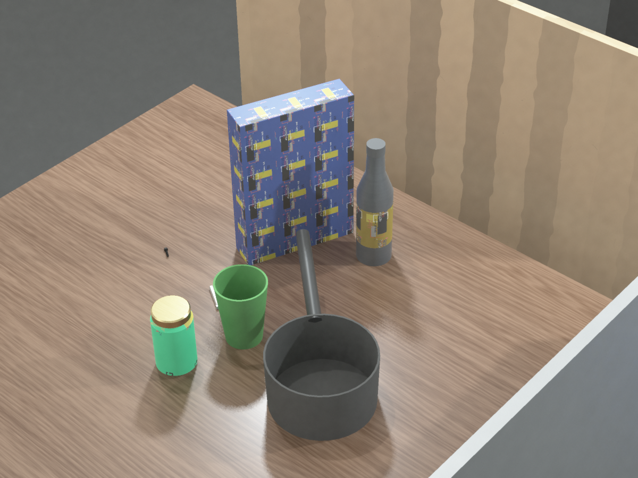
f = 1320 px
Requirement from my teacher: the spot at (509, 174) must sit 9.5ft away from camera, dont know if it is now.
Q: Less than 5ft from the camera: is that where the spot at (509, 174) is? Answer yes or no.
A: no
